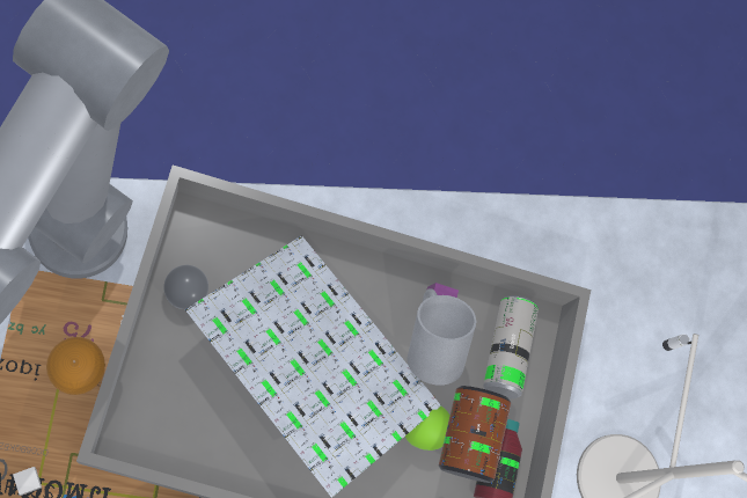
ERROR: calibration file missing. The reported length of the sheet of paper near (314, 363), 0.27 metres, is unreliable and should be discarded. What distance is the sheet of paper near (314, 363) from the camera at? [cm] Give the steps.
Real size ~ 29.7 cm
Edges: (243, 272), (386, 451)
Size in pixels = sqrt((386 - 243)**2 + (451 - 272)**2) = 229 px
Focal length ~ 1180 px
Distance from the camera = focal length * real size / size in pixels = 1180 * 29.7 / 229 = 153.0 cm
